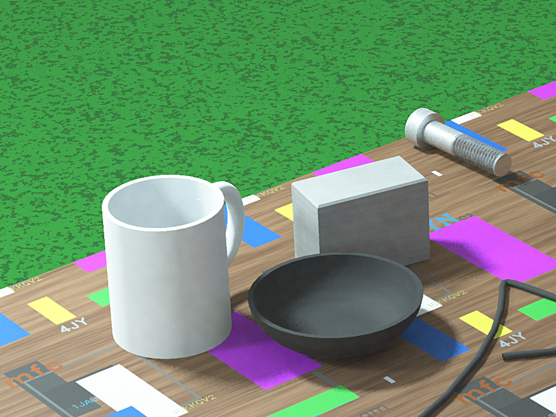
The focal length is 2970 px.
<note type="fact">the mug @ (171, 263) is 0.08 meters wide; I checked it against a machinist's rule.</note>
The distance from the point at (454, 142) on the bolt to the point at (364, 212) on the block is 0.18 meters.
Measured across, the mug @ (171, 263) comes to 0.08 meters.
